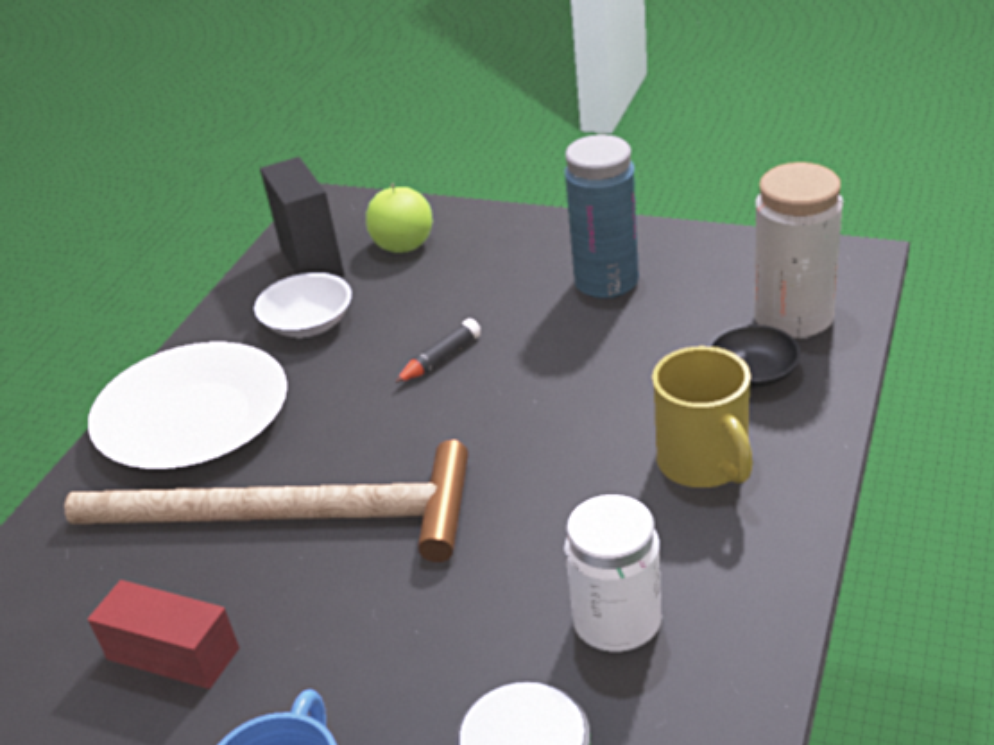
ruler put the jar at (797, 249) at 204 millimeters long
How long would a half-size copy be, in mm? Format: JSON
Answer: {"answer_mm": 102}
